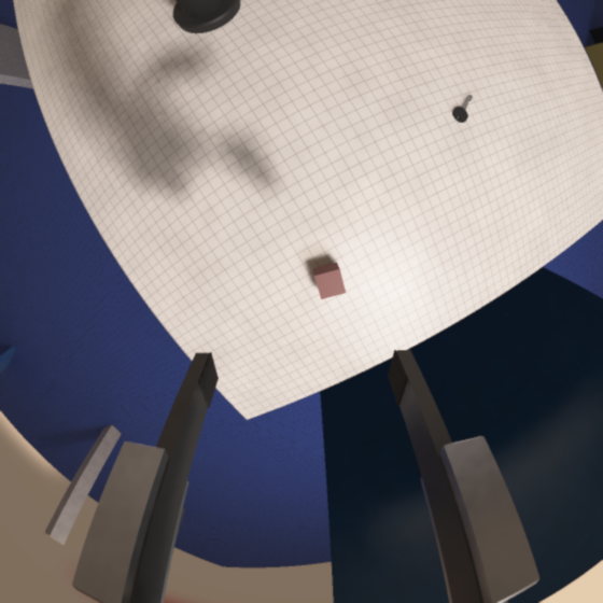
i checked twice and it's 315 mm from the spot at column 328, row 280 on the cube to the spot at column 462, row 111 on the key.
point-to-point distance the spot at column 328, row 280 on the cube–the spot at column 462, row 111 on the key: 315 mm
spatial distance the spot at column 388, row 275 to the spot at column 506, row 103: 351 mm
